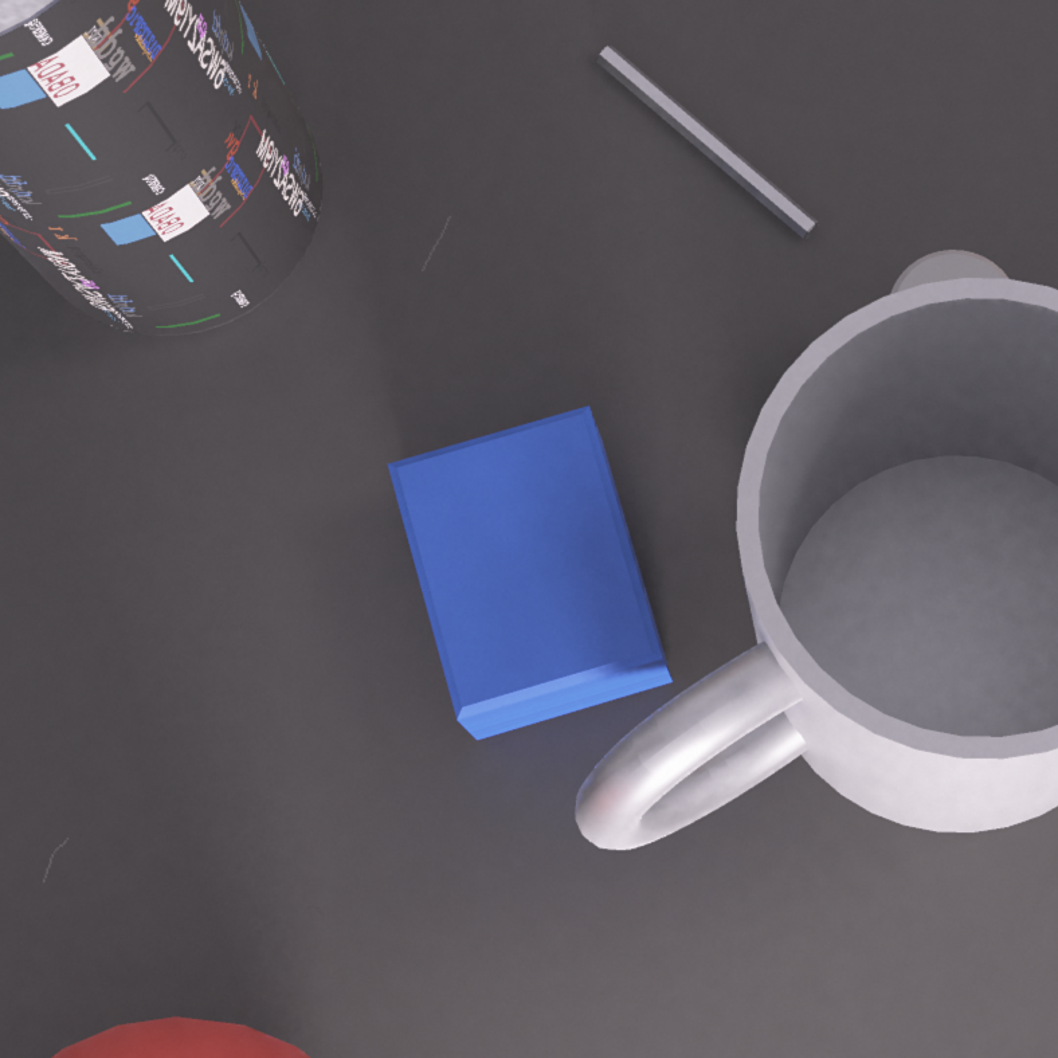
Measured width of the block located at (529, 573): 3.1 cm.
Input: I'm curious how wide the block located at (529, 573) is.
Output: The block located at (529, 573) measures 3.1 cm across.
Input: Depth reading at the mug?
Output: Along the camera's viewing axis, the mug is 40.2 cm out.
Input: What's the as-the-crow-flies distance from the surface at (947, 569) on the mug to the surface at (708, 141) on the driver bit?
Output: The segment joining the surface at (947, 569) on the mug and the surface at (708, 141) on the driver bit has a length of 8 cm.
